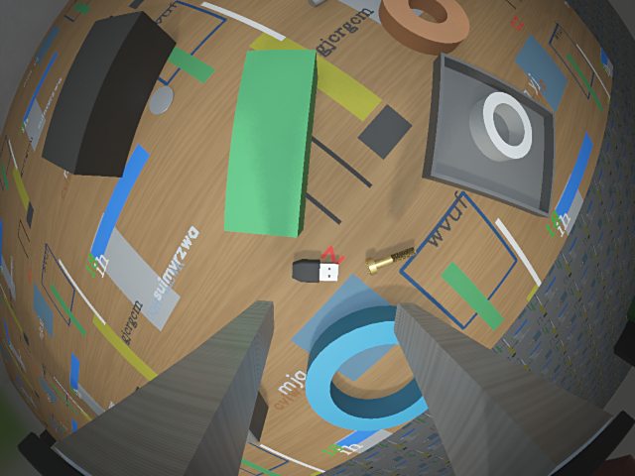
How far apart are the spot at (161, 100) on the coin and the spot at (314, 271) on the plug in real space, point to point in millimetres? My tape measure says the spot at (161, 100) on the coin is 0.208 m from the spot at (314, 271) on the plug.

208 millimetres

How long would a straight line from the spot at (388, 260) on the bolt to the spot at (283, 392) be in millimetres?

about 166 millimetres

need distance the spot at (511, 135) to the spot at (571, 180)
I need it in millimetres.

about 119 millimetres

